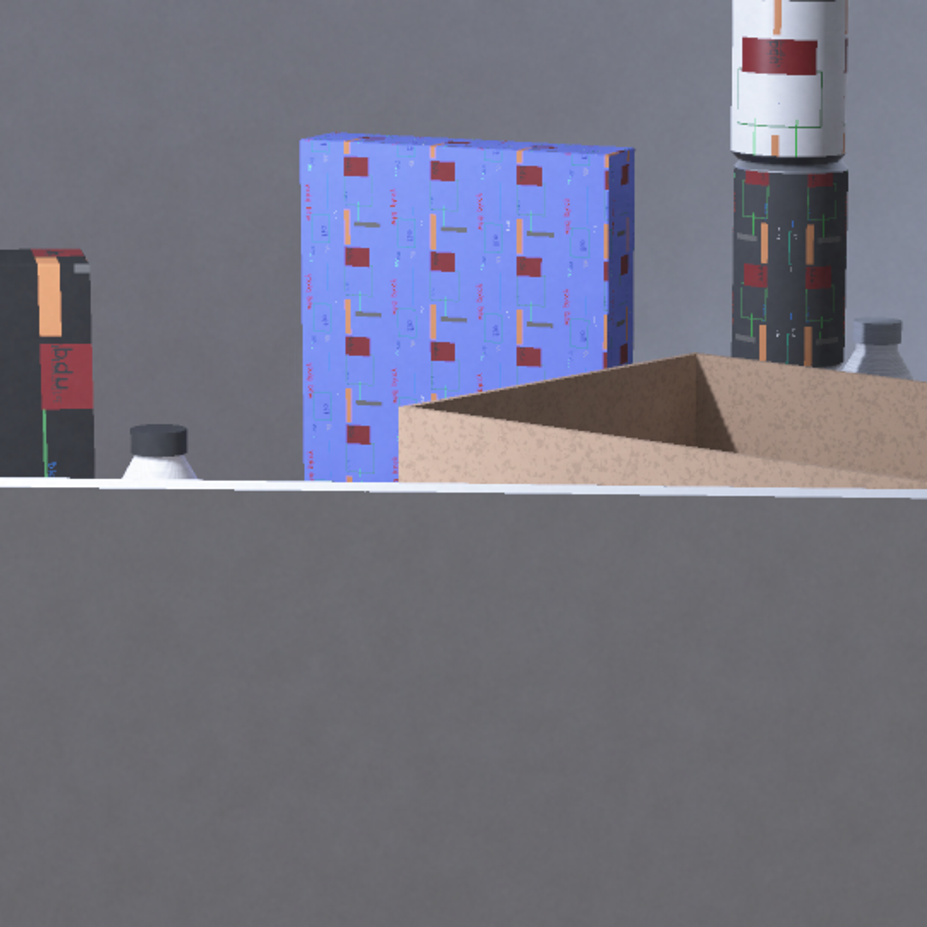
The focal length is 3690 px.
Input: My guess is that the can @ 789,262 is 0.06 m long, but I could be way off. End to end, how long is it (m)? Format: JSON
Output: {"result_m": 0.11}
